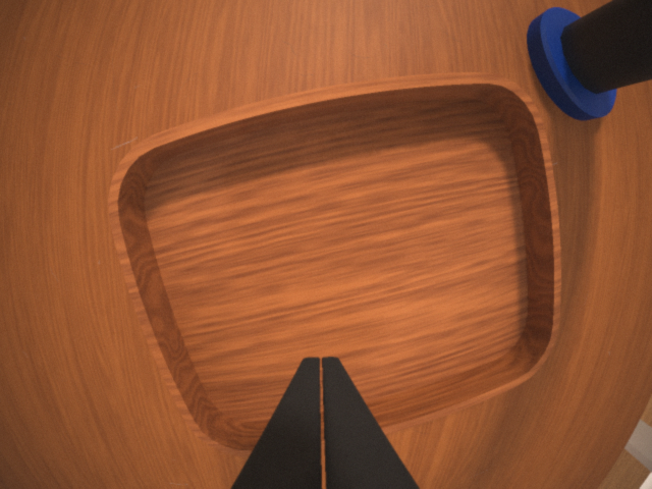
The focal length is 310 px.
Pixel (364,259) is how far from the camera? 16.6 centimeters
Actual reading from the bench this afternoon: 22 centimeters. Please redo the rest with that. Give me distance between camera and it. 22 centimeters
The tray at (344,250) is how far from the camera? 21.8 centimeters
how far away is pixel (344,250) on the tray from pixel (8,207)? 34.5 centimeters
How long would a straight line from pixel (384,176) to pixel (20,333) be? 41.4 centimeters
